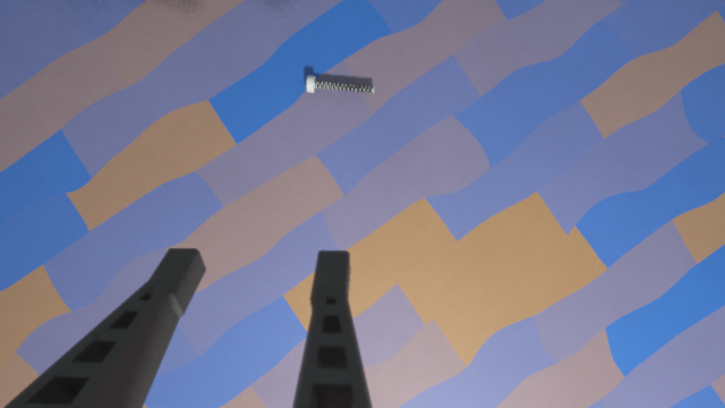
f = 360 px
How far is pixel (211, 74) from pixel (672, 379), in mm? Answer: Estimated: 334 millimetres.
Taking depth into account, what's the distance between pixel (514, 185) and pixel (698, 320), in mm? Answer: Somewhere around 141 millimetres.
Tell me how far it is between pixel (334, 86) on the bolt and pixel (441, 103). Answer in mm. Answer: Looks like 64 millimetres.
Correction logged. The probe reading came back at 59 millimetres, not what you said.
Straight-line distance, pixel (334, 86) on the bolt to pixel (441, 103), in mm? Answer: Based on your figure, 59 millimetres.
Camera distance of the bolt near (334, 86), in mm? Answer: 193 millimetres.
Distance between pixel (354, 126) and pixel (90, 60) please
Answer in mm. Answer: 146 millimetres
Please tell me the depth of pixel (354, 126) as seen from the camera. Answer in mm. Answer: The depth is 199 millimetres.
